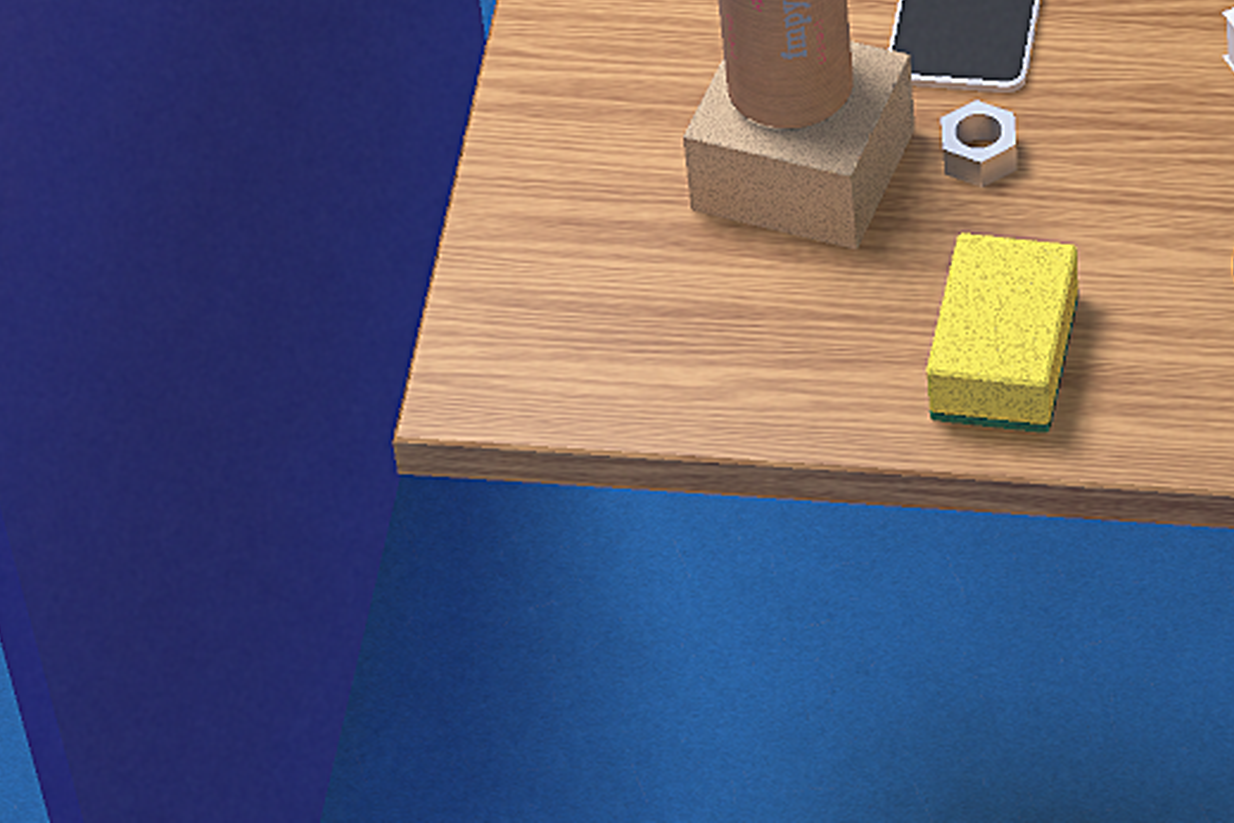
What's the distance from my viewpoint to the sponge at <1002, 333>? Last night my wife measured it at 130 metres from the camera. I think there's been a mix-up: it looks like 2.9 metres, not 130 metres.
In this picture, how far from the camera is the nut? 3 metres
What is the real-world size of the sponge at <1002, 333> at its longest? 0.1 metres
